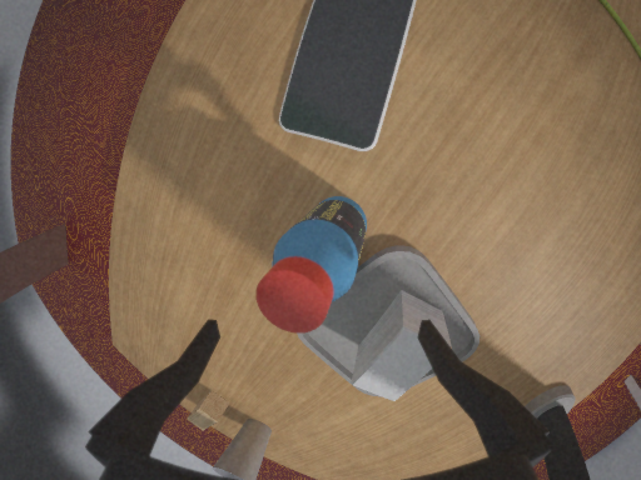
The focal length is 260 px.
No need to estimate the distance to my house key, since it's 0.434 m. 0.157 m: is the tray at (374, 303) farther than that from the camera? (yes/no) Yes.
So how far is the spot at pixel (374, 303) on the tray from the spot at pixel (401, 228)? 0.069 m.
